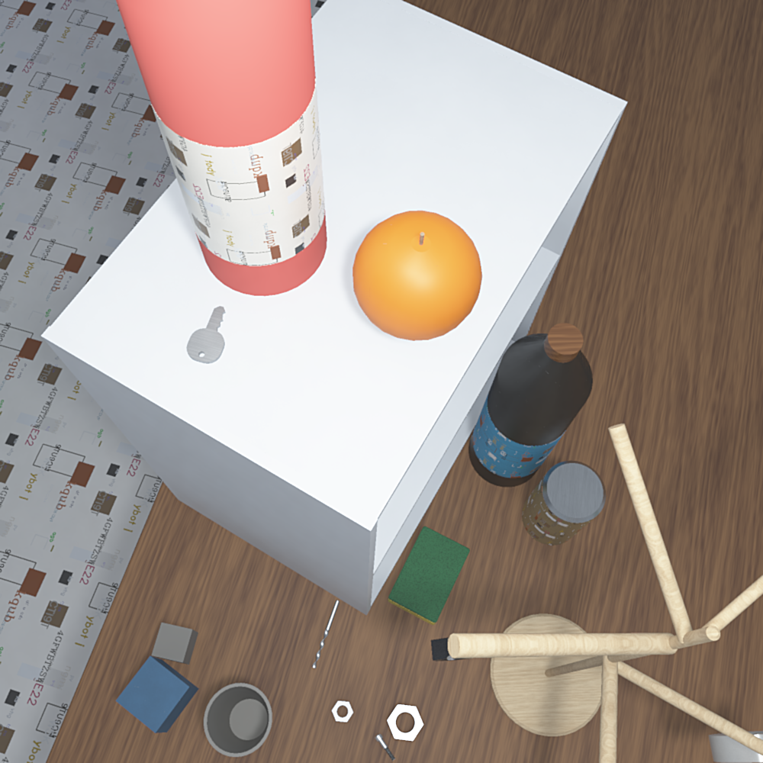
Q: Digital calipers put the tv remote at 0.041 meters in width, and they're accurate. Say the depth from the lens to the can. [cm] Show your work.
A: True size ≈ 6.2 cm
Opposite edges: (540, 481), (584, 525)
Apparent size = √((584 − 540)² + (525 − 481)²) = 62 px
Focal length ≈ 800 px
Depth = focal length × true size / apparent size = 800 × 6.2 / 62 = 80.0 cm
